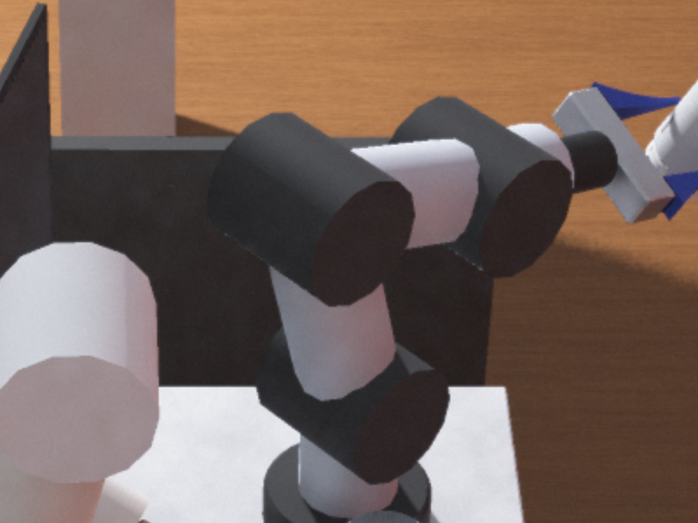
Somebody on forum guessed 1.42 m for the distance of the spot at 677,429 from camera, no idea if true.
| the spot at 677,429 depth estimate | 3.64 m |
